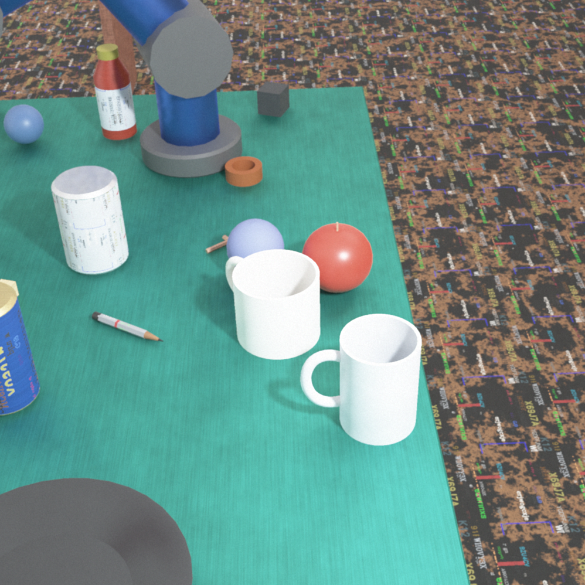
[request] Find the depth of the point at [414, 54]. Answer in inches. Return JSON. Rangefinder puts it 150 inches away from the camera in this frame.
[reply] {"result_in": 150}
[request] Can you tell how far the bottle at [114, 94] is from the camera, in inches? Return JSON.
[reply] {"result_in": 52.8}
